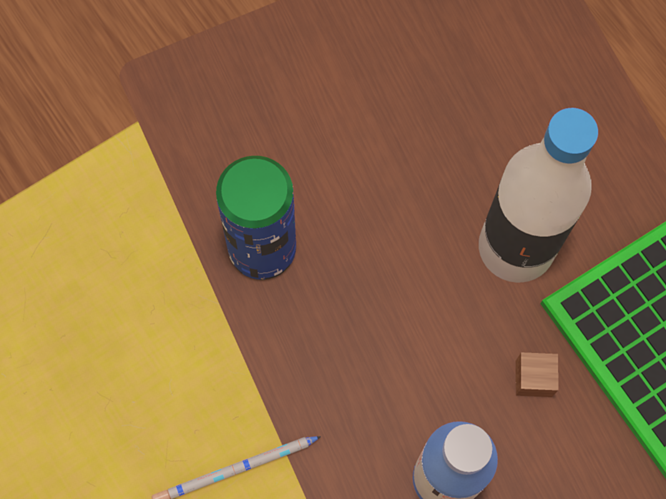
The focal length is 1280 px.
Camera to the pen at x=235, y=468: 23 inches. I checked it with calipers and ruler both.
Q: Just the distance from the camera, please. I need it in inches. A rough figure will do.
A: That's 23 inches.
